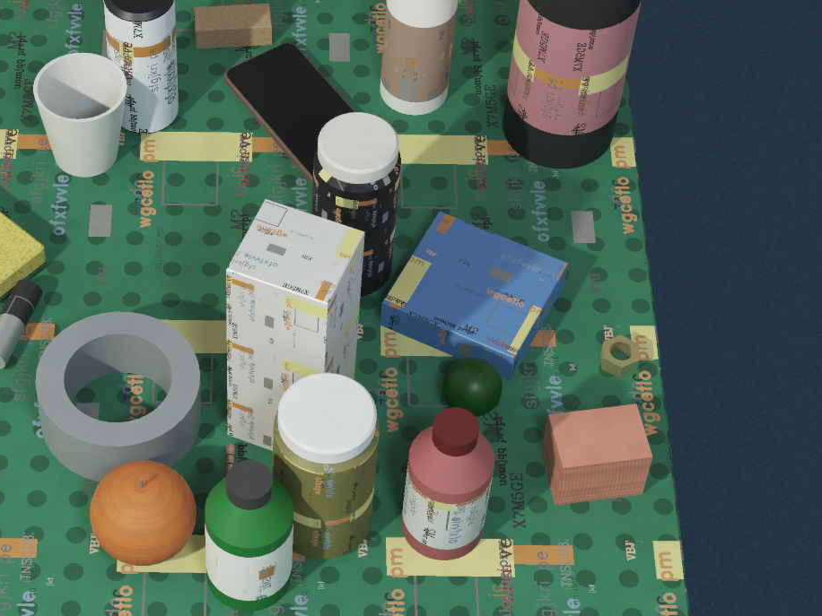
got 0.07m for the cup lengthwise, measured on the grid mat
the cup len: 0.07m.
